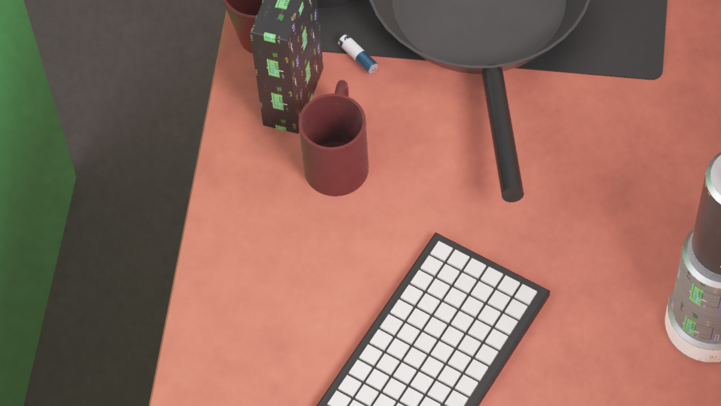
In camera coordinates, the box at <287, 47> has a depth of 196 centimetres.
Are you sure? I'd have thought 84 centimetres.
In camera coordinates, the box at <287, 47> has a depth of 196 centimetres.
